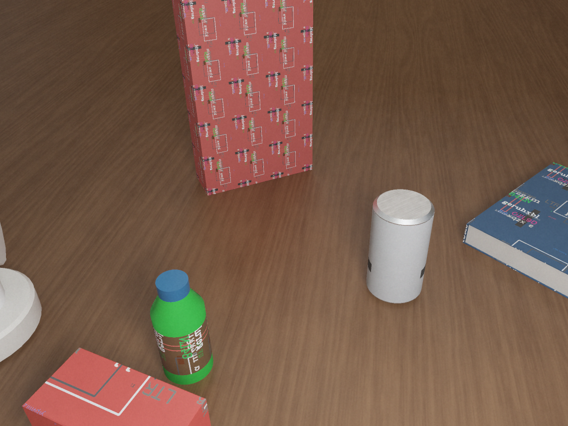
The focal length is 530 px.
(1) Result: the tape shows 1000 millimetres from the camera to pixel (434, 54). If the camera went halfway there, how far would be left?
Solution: 500 millimetres
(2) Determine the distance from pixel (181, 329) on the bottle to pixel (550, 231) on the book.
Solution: 365 millimetres
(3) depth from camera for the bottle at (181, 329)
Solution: 379 millimetres
